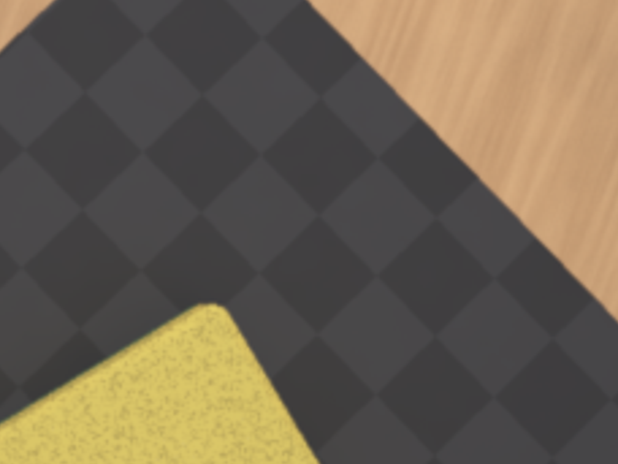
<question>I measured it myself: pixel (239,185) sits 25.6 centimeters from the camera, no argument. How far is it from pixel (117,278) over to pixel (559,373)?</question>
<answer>It comes to 10.7 centimeters.</answer>
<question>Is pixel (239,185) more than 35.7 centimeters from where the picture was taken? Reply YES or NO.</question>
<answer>NO</answer>
